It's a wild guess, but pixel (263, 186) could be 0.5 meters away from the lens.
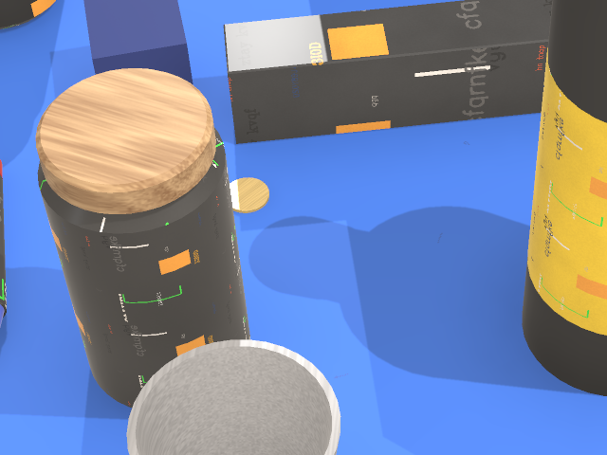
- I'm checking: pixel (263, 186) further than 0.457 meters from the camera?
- Yes
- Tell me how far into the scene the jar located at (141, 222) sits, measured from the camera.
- About 0.496 meters
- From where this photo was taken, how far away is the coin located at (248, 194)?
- About 0.663 meters
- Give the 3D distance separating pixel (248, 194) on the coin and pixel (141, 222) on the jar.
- About 0.17 meters
